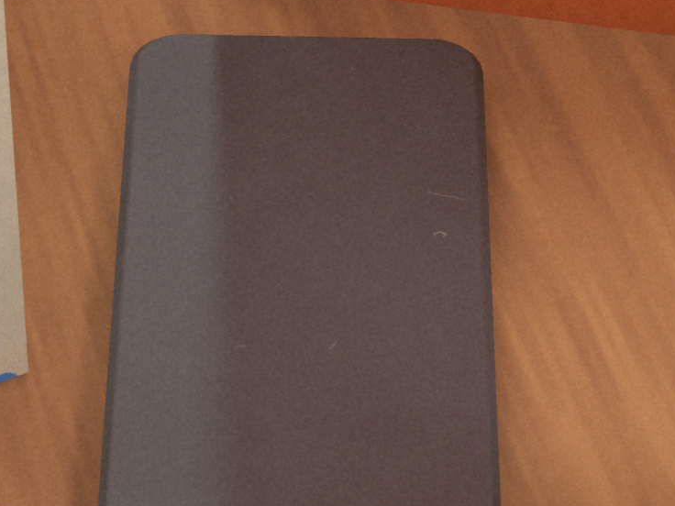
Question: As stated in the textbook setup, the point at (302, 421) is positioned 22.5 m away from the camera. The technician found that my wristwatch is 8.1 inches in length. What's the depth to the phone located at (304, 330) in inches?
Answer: 23.1 inches

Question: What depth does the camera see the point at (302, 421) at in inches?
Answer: Roughly 22.5 inches. The 22.5 m figure must have the wrong number or unit.

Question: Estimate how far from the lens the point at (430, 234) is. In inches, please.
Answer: 23.9 inches

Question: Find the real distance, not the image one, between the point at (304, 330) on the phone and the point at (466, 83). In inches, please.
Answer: 2.9 inches

